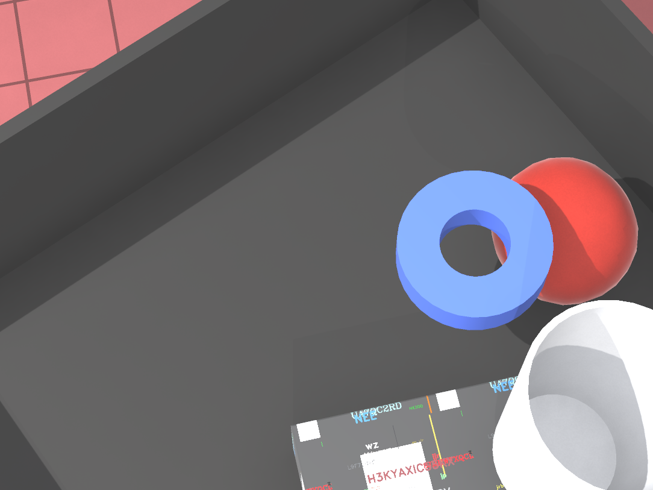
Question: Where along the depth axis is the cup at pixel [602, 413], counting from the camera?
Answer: 78.3 cm.

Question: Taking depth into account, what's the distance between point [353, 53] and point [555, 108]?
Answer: 10.9 cm.

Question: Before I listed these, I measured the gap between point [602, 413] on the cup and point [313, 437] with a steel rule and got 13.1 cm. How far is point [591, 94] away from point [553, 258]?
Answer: 10.1 cm.

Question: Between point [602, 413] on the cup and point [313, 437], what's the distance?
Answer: 13.1 cm.

